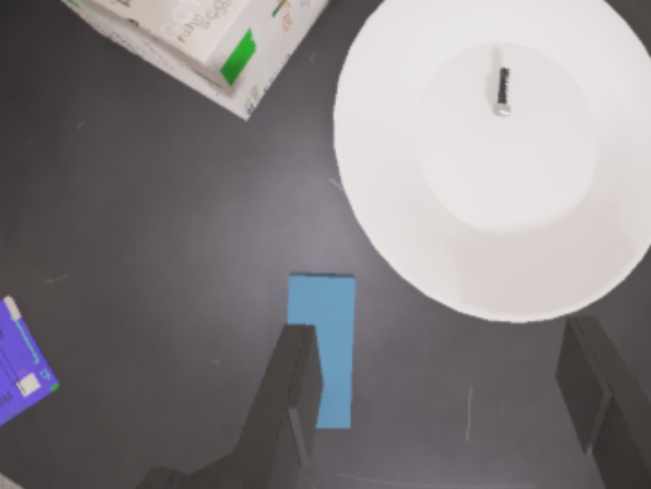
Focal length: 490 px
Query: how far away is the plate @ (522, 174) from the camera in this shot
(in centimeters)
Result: 21.6 cm
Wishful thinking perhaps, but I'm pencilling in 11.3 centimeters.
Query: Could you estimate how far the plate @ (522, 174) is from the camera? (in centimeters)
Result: 21.6 cm
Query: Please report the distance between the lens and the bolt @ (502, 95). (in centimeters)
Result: 20.8 cm
